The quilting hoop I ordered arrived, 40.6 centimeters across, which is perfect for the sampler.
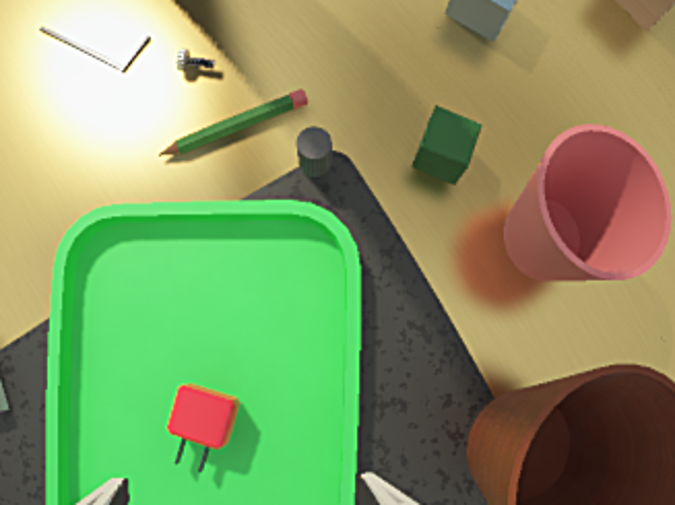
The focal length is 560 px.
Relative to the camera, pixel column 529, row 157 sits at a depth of 31.3 centimeters.
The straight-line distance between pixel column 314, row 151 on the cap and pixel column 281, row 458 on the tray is 15.7 centimeters.
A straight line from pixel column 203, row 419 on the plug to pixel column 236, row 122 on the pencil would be 16 centimeters long.
